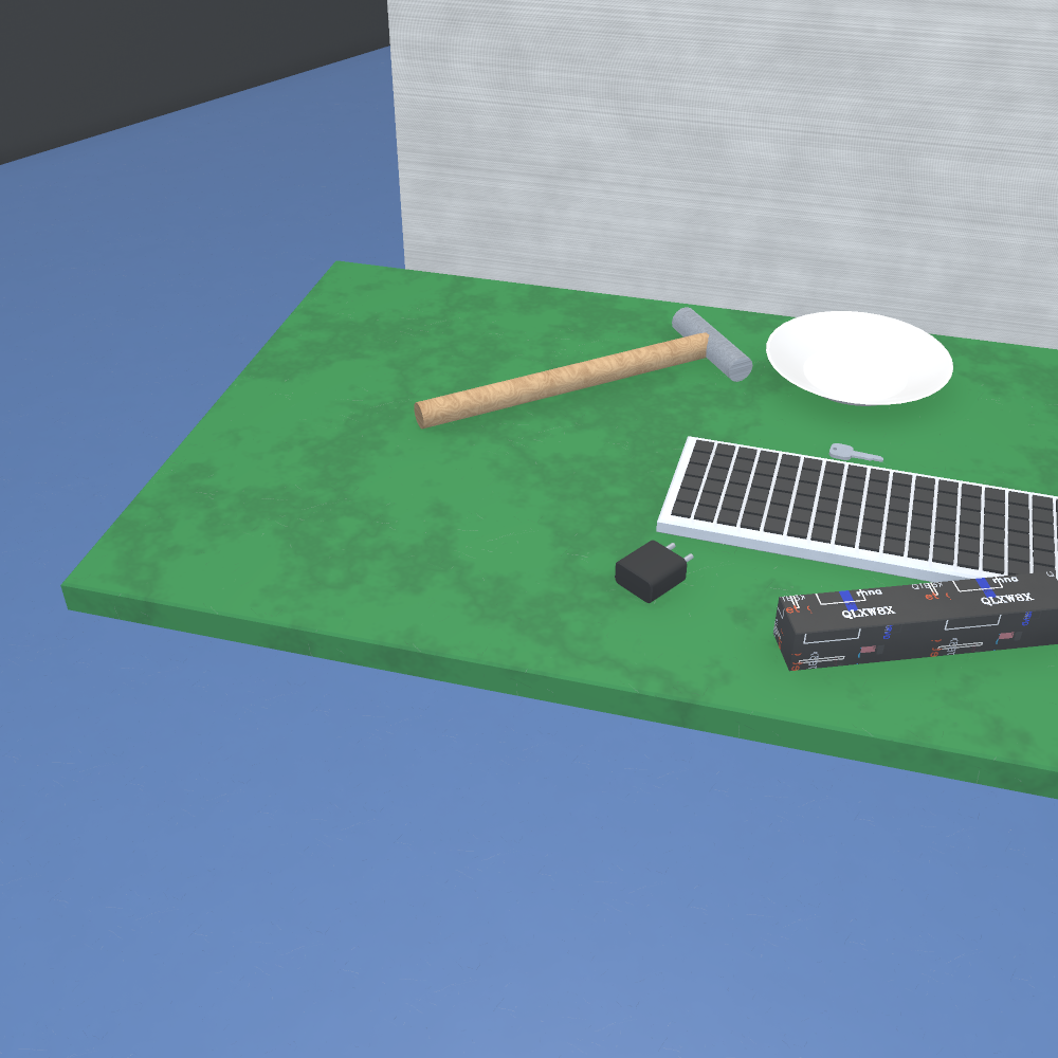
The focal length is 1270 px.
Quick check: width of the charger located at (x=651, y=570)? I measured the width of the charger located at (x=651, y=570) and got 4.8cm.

4.8cm.

